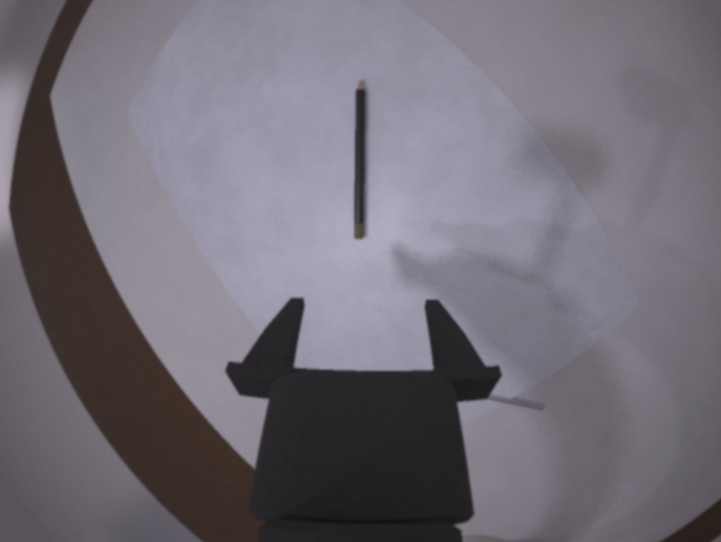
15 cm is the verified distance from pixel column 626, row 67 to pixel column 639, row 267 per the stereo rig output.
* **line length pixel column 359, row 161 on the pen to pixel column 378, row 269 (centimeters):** 8
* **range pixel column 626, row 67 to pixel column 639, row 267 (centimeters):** 15
